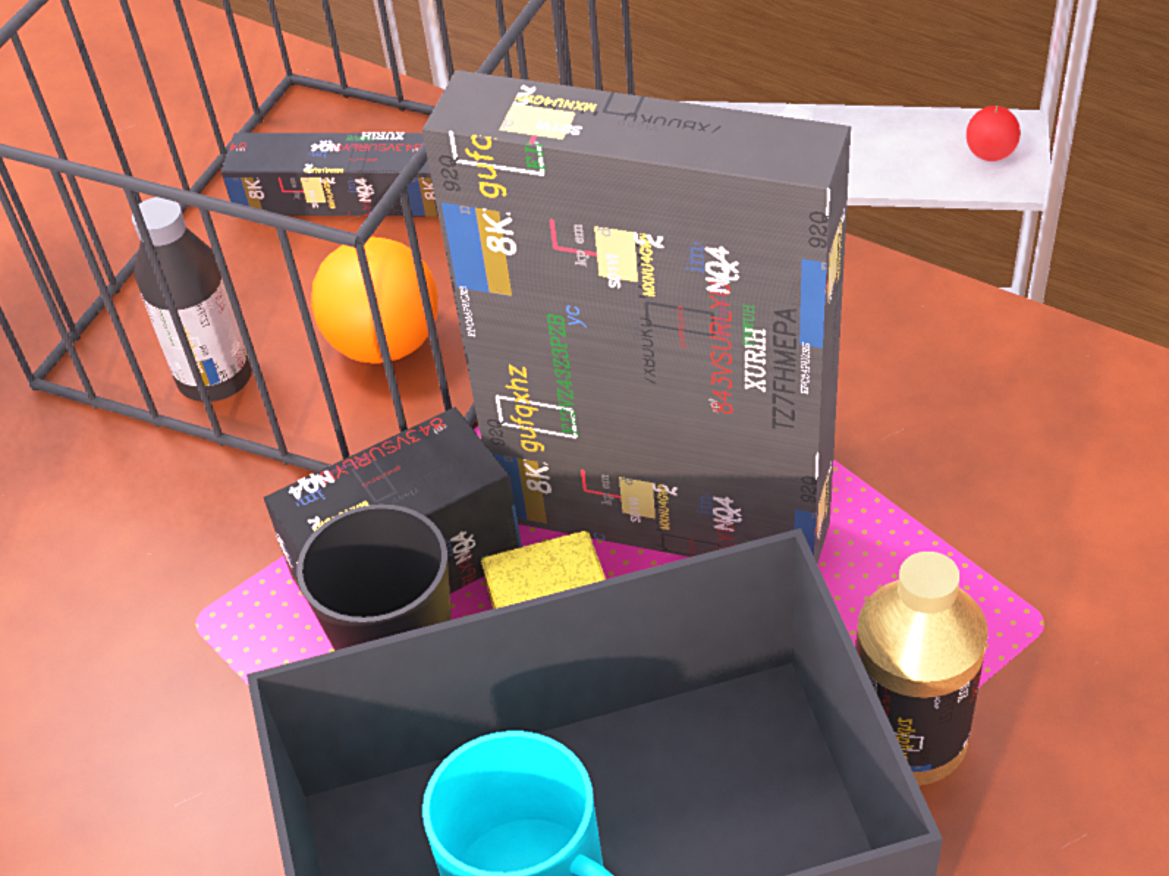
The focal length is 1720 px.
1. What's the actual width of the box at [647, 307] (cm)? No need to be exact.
around 21 cm
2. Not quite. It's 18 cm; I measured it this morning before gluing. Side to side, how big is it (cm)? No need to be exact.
18 cm
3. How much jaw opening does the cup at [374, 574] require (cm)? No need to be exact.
around 7 cm
